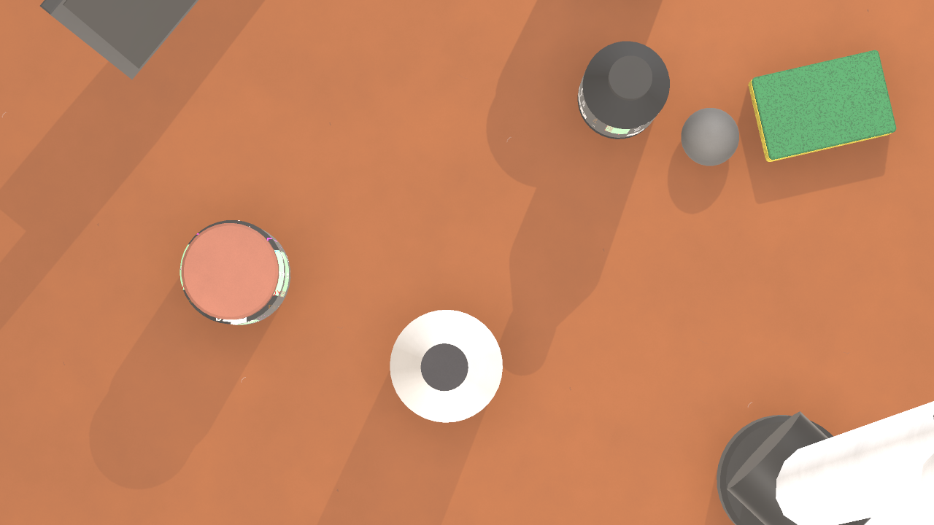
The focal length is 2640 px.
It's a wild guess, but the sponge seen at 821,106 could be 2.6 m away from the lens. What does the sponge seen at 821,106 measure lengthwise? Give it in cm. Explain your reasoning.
Distance from the camera ≈ 194.0 cm
Endpoints: (757, 120), (887, 91)
Size in pixels = √((887 − 757)² + (120 − 91)²) = 133 px
True size = distance from the camera × size in pixels ÷ focal length = 194.0 × 133 ÷ 2640 = 9.8 cm
